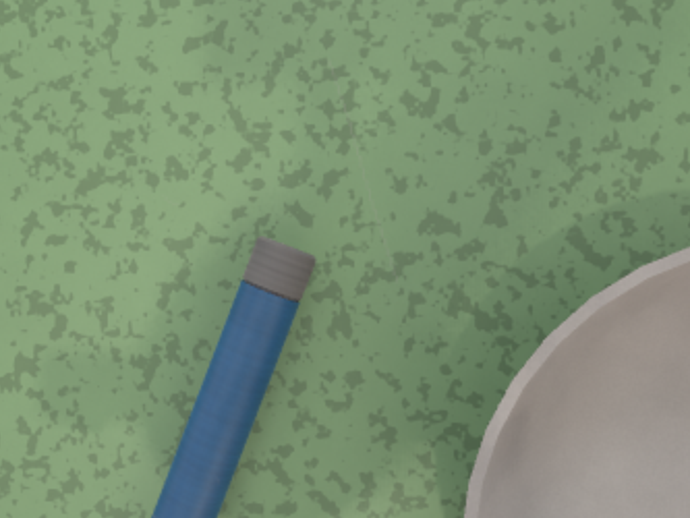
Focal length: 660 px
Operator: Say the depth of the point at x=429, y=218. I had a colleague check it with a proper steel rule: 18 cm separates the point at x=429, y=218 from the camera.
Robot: It's 18 cm away.
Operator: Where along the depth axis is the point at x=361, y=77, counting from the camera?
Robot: Depth: 17.9 cm.
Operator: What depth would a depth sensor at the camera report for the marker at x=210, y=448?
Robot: 16.1 cm.
